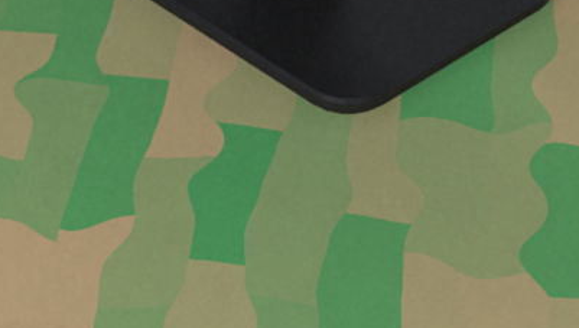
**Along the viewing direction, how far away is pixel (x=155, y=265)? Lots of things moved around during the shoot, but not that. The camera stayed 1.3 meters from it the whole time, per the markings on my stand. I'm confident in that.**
1.3 meters

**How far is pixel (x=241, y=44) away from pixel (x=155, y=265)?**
roughly 0.17 meters

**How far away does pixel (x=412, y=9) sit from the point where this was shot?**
roughly 1.45 meters

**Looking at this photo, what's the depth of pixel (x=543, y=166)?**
roughly 1.36 meters

